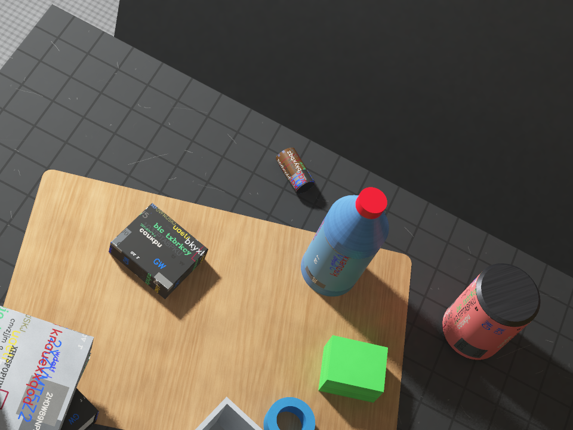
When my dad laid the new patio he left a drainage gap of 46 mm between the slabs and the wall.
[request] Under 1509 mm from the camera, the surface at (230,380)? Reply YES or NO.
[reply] YES
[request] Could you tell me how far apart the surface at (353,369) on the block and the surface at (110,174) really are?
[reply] The distance is about 355 mm.
